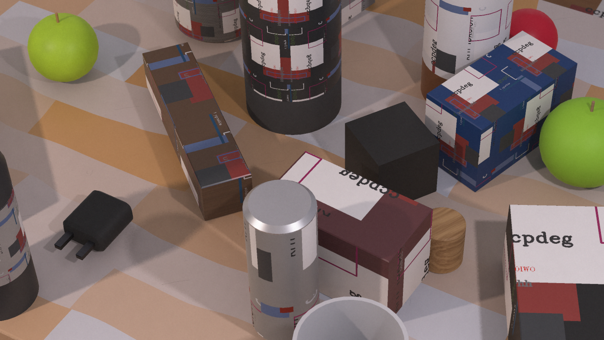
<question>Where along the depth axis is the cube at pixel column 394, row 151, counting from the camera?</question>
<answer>1037 mm</answer>
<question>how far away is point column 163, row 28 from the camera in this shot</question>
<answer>1250 mm</answer>
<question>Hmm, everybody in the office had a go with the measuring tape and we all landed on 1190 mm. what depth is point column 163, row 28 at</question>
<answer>1190 mm</answer>
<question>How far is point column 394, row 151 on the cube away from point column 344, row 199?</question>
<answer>81 mm</answer>
